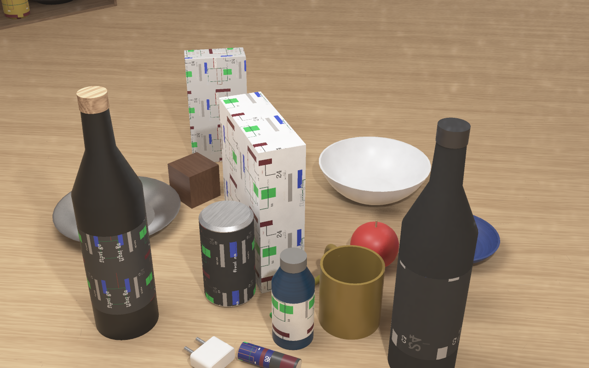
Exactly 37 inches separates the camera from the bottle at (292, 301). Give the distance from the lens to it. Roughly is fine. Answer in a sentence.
The camera is separated from the bottle at (292, 301) by 37 inches.
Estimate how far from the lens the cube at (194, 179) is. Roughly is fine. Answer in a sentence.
The camera sees the cube at (194, 179) at a depth of 50 inches.
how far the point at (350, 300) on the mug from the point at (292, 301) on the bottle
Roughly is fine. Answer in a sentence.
Measured point to point, the point at (350, 300) on the mug and the point at (292, 301) on the bottle are 3 inches apart.
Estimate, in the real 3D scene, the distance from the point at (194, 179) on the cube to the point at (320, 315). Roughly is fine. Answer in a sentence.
The straight-line distance between the point at (194, 179) on the cube and the point at (320, 315) is 15 inches.
